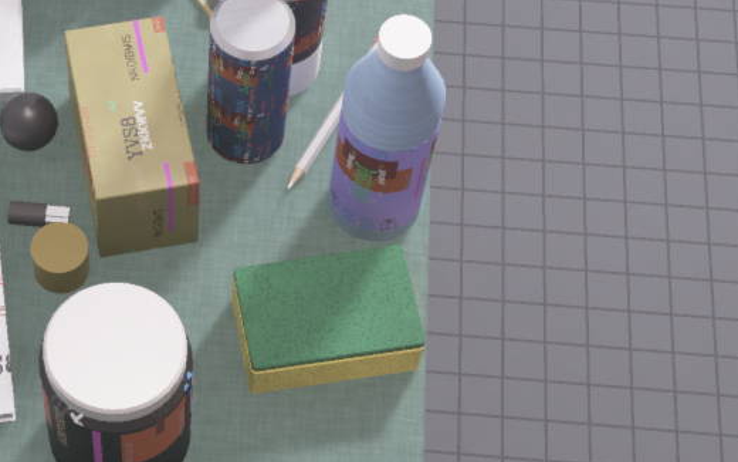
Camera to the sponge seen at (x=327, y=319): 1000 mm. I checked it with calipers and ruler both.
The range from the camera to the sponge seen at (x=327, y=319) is 1000 mm.
